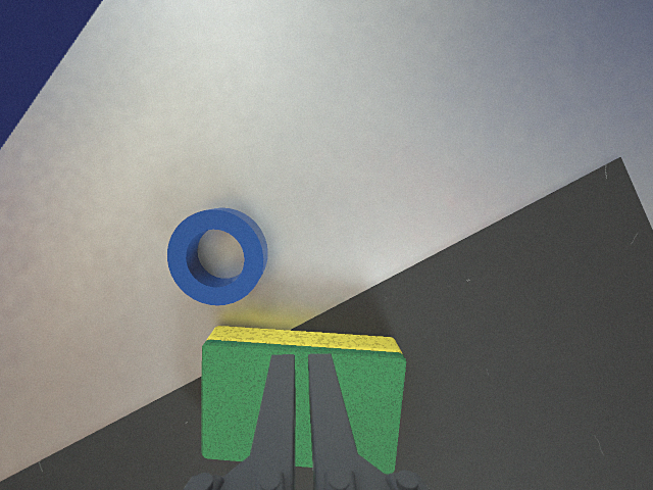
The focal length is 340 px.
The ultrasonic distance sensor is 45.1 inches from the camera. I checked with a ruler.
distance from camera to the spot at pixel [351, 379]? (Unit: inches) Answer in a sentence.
The spot at pixel [351, 379] has a depth from the camera of 7.2 inches.

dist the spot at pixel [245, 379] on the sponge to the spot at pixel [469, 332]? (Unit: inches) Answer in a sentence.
The Euclidean distance from the spot at pixel [245, 379] on the sponge to the spot at pixel [469, 332] measures 5.3 inches.

